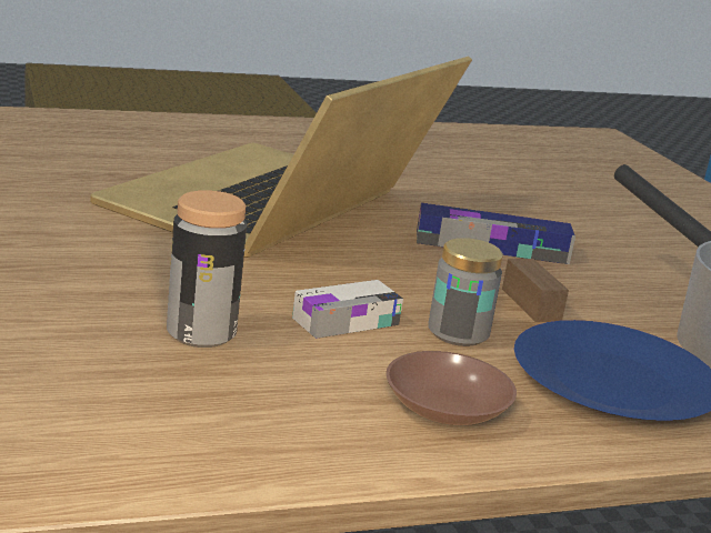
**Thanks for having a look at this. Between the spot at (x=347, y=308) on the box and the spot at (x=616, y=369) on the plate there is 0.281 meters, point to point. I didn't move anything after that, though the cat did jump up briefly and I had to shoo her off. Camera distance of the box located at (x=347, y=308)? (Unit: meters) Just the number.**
1.118

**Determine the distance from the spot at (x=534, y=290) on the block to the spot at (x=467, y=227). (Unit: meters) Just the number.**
0.19

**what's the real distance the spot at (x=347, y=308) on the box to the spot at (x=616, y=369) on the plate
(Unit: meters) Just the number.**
0.281

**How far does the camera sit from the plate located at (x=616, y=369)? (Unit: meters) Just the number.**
1.126

